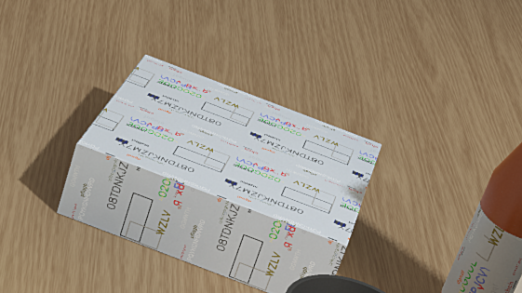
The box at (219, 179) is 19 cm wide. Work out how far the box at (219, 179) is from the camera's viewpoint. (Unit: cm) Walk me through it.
Physical size = 19.0 cm (as stated)
Opposite edges: (89, 129), (351, 228)
Size in the image = sqrt((351 - 89)^2 + (228 - 129)^2) = 280 px
Focal length ≈ 1560 px
Distance from the camera = focal length * physical size / size in the image = 1560 * 19.0 / 280 = 105.9 cm
